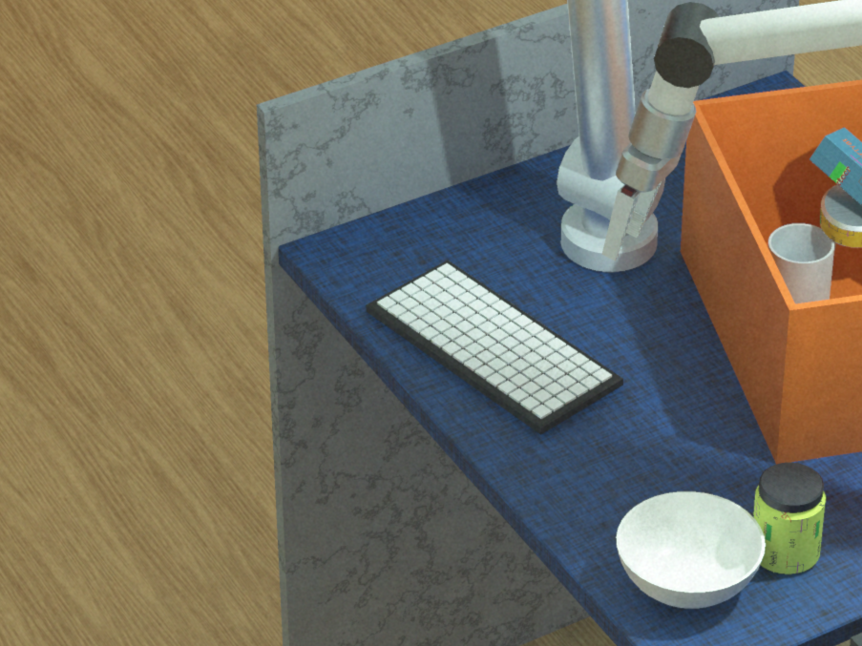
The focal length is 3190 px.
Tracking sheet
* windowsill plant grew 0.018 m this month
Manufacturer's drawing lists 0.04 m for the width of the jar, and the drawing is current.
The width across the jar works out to 0.04 m.
